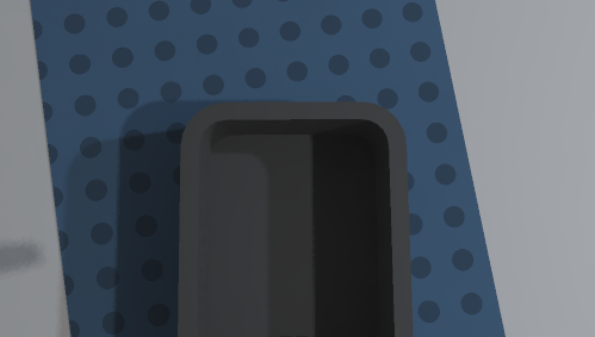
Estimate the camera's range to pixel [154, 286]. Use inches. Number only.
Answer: 12.4
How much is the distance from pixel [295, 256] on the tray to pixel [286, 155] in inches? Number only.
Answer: 2
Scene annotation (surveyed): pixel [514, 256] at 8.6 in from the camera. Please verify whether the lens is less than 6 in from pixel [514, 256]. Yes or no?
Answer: No.
